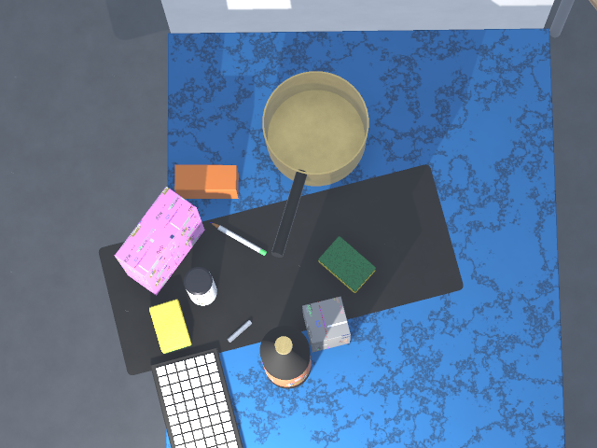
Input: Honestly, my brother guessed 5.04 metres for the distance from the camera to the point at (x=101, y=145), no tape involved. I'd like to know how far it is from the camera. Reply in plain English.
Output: The point at (x=101, y=145) has a depth from the camera of 4.35 metres.
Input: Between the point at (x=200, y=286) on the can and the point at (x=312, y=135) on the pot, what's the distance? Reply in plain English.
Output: The 3D distance between the point at (x=200, y=286) on the can and the point at (x=312, y=135) on the pot comes to 0.4 metres.
